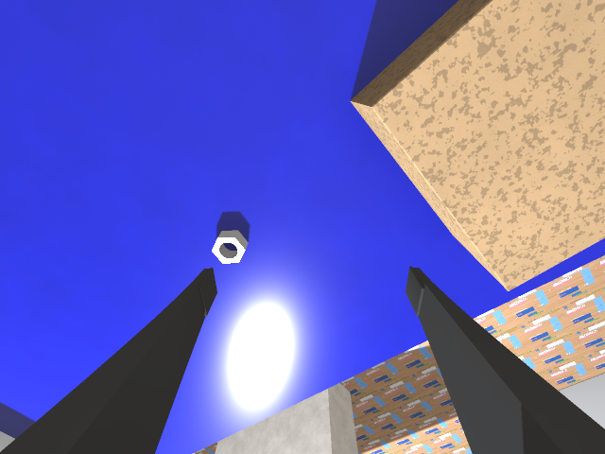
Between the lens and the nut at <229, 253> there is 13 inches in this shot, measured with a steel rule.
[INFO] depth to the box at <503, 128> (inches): 7
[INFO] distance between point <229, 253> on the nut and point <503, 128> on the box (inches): 10.8
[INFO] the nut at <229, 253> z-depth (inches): 13
